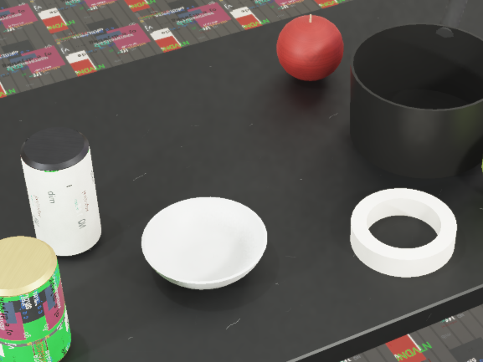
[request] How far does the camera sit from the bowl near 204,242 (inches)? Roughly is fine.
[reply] 46 inches
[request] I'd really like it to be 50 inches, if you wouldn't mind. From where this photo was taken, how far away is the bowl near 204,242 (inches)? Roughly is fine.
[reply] 46 inches
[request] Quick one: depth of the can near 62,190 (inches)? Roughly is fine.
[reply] 43 inches
